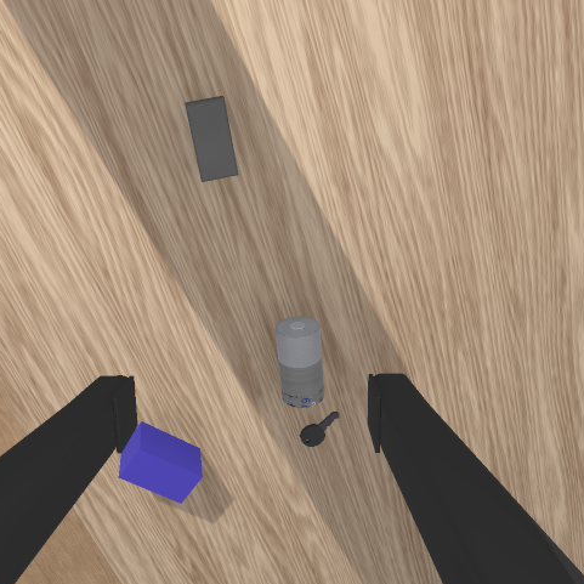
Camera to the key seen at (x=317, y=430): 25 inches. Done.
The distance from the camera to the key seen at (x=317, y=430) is 25 inches.
